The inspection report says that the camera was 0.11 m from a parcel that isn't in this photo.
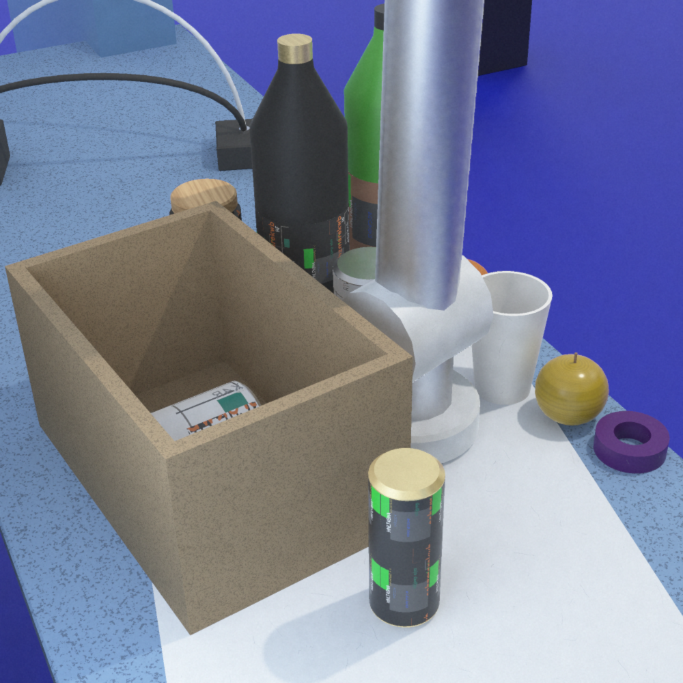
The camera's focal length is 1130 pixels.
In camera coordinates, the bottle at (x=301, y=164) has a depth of 0.988 m.
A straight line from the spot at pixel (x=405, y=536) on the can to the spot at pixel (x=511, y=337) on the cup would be 0.281 m long.
